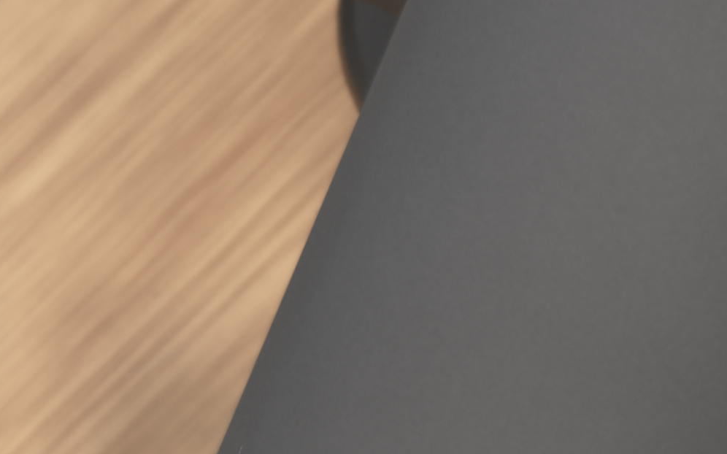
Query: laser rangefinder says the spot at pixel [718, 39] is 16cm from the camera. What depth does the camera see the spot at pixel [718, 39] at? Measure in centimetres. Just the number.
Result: 16
